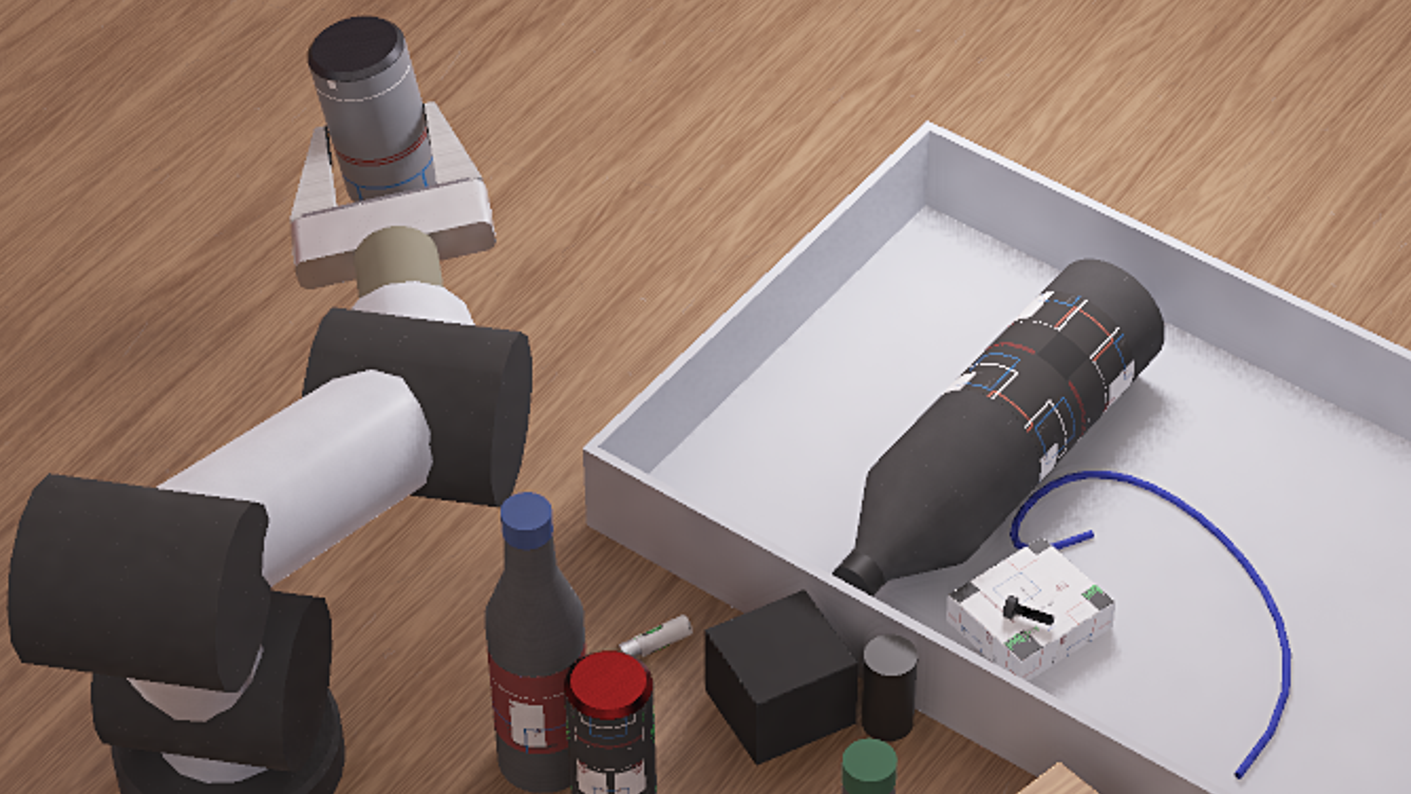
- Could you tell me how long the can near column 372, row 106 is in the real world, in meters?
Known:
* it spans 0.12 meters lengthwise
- 0.12 meters
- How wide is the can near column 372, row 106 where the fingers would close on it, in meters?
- 0.06 meters
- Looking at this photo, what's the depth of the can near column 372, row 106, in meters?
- 2.22 meters
